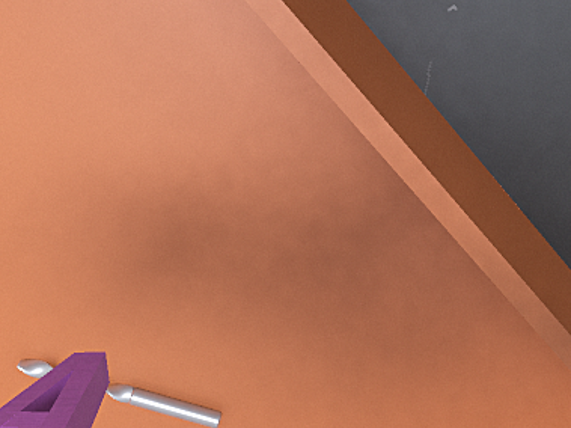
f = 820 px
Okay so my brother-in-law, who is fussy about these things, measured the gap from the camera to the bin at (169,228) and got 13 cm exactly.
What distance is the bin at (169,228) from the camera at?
13 cm.

